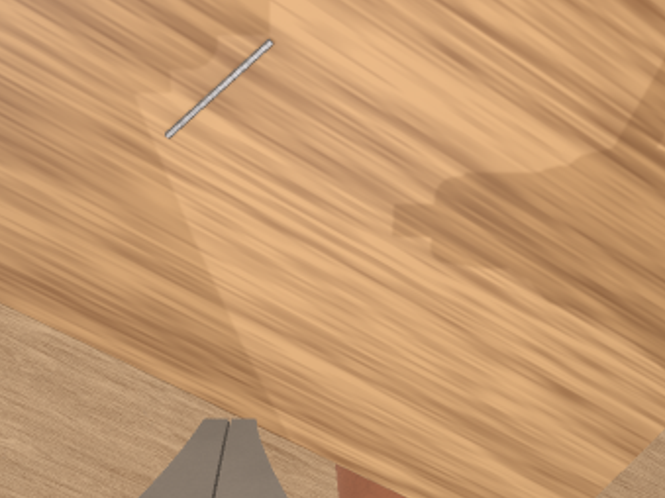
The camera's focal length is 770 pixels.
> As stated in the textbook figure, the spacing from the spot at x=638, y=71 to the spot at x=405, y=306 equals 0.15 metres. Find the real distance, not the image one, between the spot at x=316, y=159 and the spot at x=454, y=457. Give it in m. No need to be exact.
0.19 metres
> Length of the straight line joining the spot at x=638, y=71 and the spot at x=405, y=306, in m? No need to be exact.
0.15 metres
